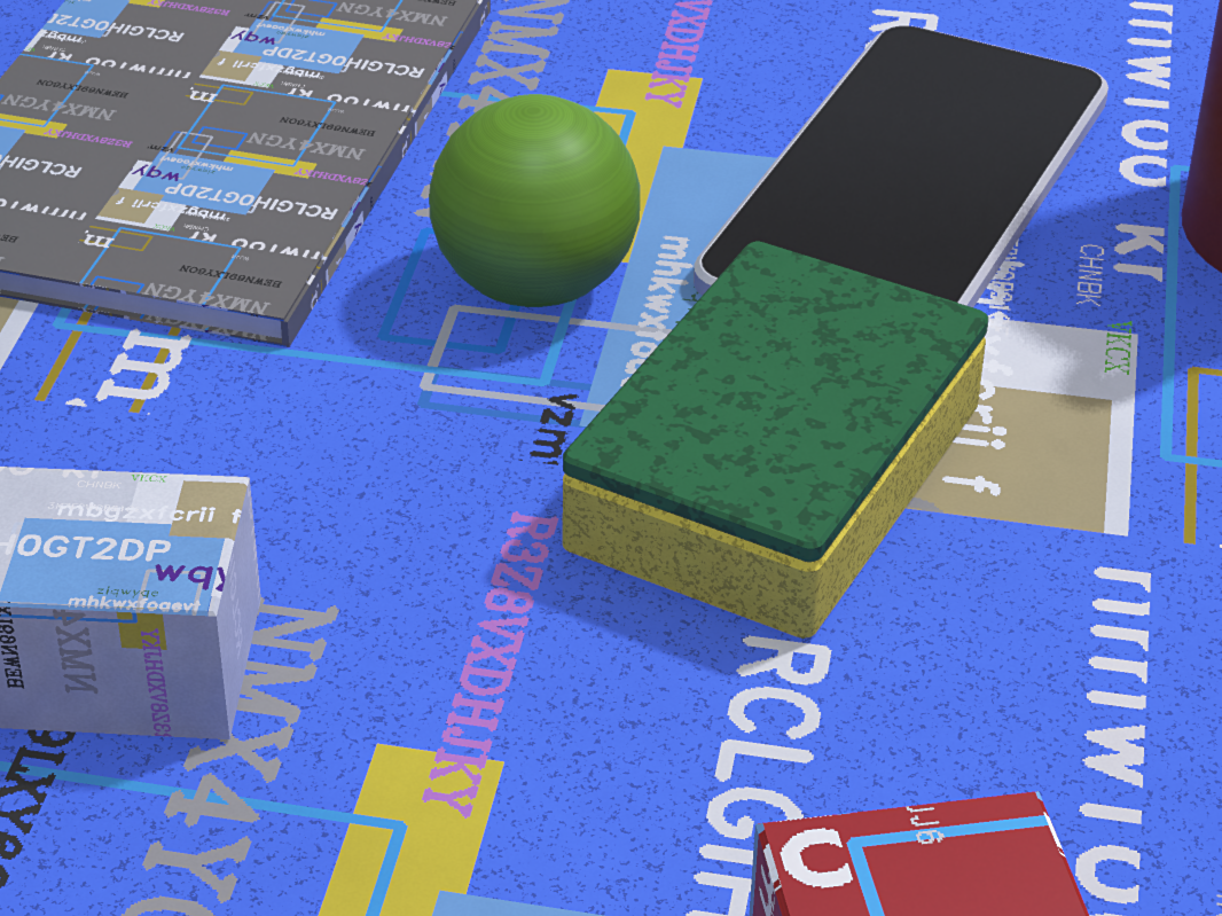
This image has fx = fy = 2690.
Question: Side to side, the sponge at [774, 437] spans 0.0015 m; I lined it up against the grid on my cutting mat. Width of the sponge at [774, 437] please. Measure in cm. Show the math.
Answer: 0.0015 m can't be right, so I'll go by the picture.
Depth ≈ 65.8 cm
Opposite edges: (657, 347), (897, 518)
Span in pixels = sqrt((897 - 657)^2 + (518 - 347)^2) = 295 px
Real span = depth * span in pixels / focal length = 65.8 * 295 / 2690 = 7.2 cm
